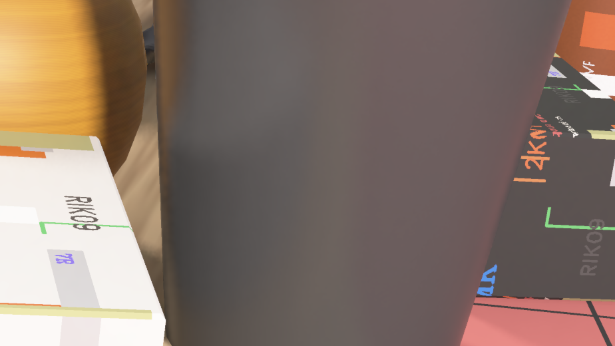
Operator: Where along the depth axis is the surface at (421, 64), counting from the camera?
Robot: 376 millimeters
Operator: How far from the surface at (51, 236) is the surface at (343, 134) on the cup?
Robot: 56 millimeters
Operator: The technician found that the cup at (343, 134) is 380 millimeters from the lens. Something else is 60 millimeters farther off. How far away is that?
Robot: 440 millimeters
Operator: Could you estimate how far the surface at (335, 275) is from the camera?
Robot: 393 millimeters
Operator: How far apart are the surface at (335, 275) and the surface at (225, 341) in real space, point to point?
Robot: 28 millimeters
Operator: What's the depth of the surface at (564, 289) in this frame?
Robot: 474 millimeters
